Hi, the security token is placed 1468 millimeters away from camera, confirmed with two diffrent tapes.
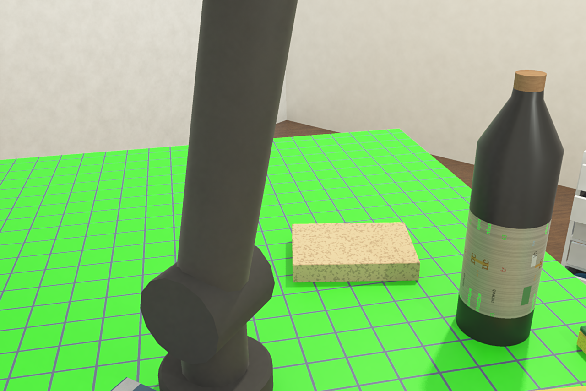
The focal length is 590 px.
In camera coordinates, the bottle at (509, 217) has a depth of 626 millimeters.
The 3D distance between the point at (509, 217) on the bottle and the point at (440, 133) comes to 2935 millimeters.
